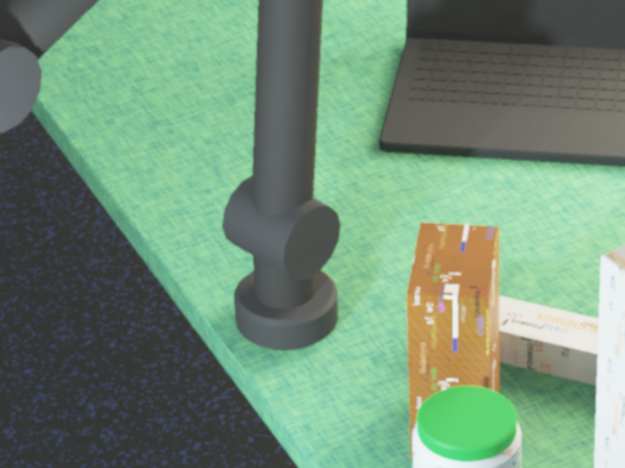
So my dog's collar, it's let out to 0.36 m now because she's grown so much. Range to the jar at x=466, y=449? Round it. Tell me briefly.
Around 1.9 m.

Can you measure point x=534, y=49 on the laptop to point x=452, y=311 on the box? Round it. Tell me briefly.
It comes to 0.7 m.

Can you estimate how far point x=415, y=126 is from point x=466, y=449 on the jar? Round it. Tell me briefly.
It's about 0.6 m.

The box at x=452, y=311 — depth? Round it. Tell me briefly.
Close to 2 m.

